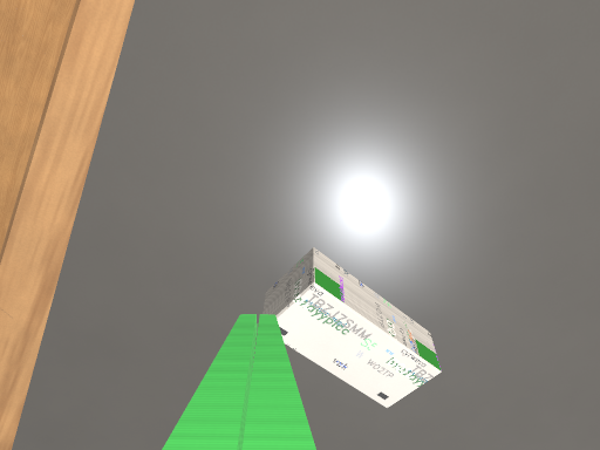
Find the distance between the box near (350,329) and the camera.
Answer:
Measured from the camera, the box near (350,329) is 195 mm away.
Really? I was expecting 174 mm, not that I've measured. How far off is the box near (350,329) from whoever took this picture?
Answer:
The distance between the lens and the box near (350,329) is 195 mm.
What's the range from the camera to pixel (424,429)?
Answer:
The z-distance from the camera to pixel (424,429) is 268 mm.
